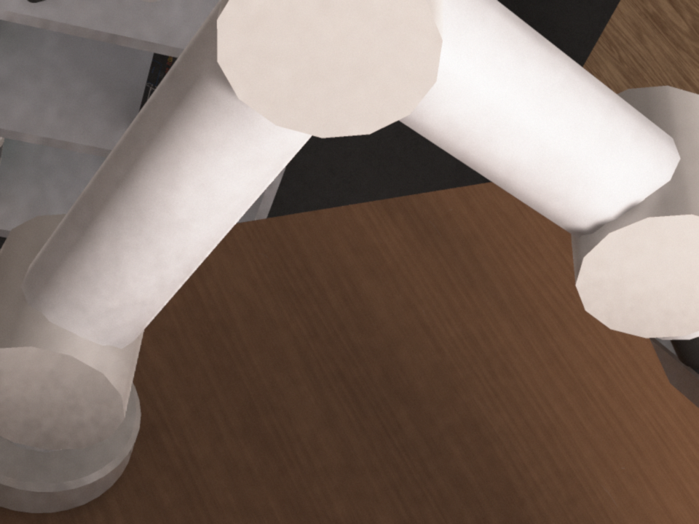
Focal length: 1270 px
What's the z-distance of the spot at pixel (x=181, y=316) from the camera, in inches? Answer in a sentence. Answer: The distance between the lens and the spot at pixel (x=181, y=316) is 39.6 in.
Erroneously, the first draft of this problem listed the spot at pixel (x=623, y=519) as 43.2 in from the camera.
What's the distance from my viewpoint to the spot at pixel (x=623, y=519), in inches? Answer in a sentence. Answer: Along the camera's viewing axis, the spot at pixel (x=623, y=519) is 39.7 in out.
